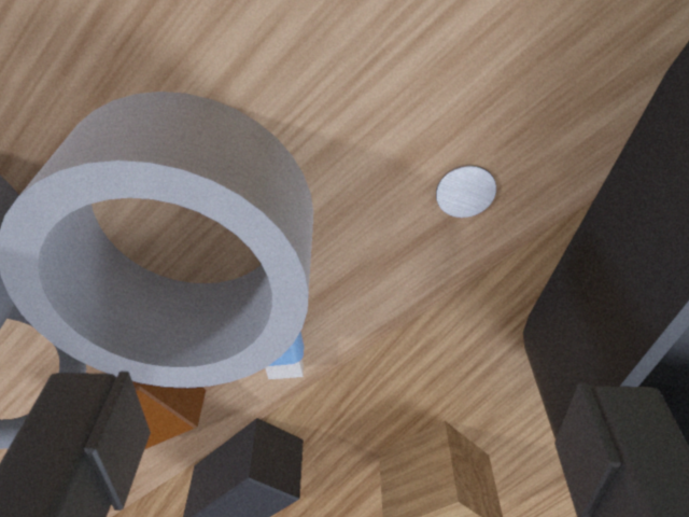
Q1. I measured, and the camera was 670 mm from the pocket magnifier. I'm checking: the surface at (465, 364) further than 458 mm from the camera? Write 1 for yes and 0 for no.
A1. 0

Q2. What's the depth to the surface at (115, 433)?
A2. 98 mm

